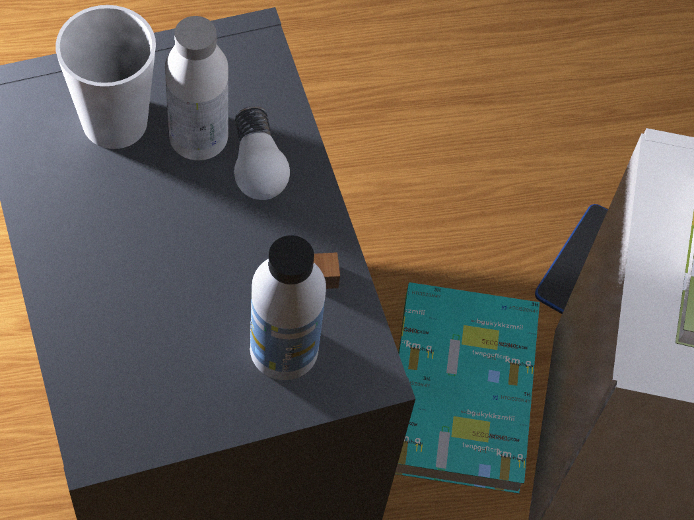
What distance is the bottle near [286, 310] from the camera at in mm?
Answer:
1024 millimeters
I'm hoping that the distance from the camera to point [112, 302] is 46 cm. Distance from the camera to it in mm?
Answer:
1138 millimeters
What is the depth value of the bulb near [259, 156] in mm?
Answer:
1157 millimeters
